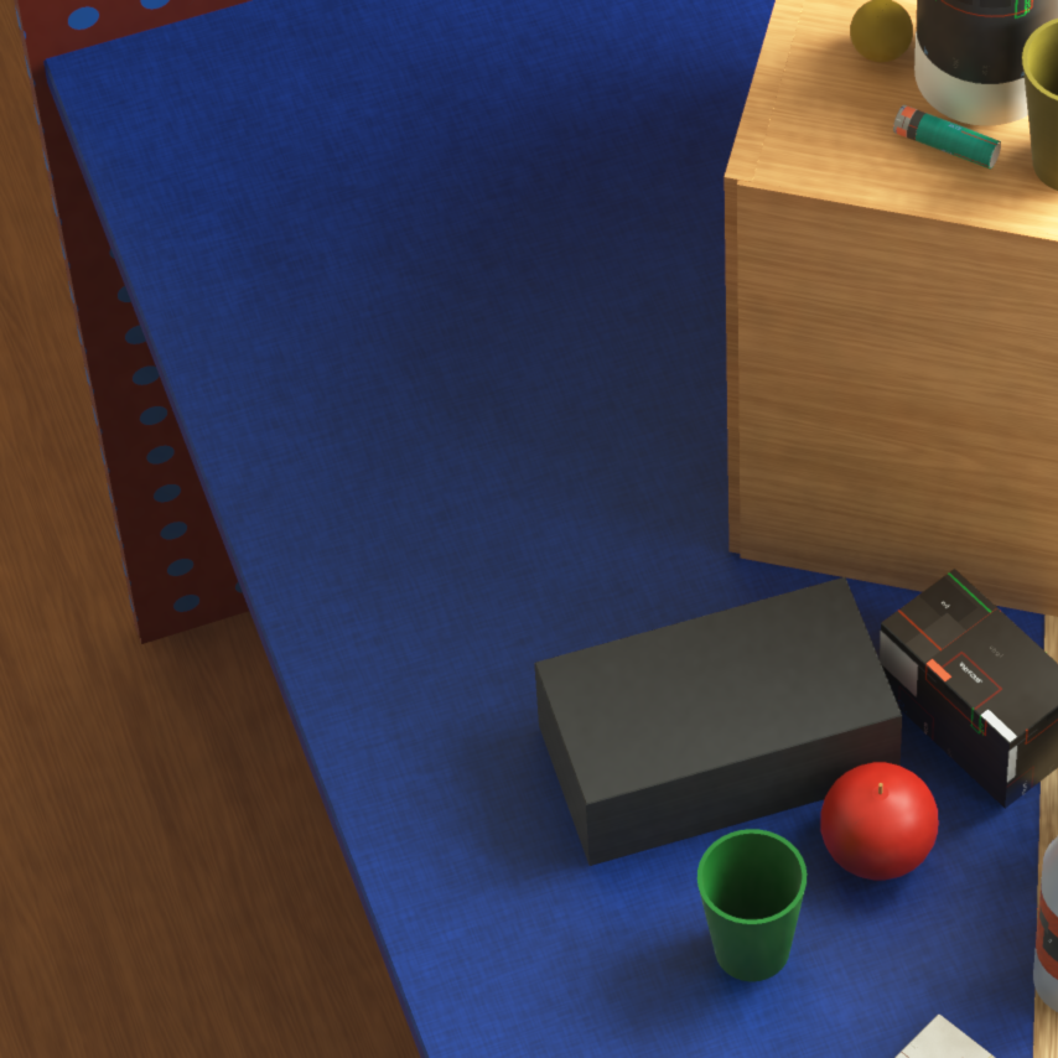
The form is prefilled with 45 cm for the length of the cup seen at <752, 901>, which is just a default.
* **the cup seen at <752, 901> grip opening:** 6 cm.
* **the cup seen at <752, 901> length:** 10 cm.
